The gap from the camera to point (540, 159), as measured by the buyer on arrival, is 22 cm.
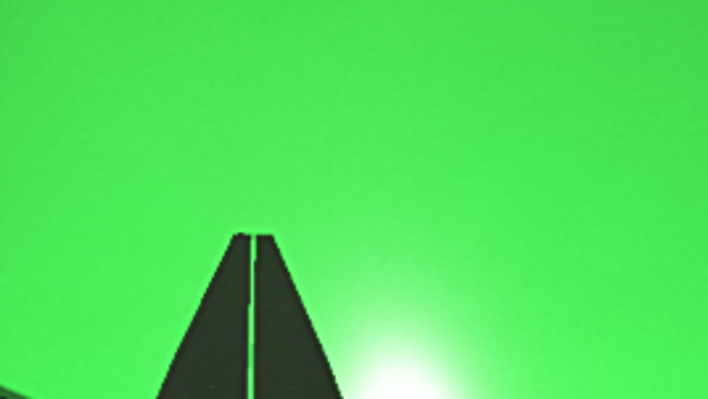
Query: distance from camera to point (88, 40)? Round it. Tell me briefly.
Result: The distance from the camera to point (88, 40) is 18 cm.
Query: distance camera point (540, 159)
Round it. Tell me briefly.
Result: The camera is separated from point (540, 159) by 22 cm.
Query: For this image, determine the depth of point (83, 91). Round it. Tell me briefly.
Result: Point (83, 91) has a depth from the camera of 19 cm.
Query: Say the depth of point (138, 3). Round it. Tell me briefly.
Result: The camera depth at point (138, 3) is 18 cm.
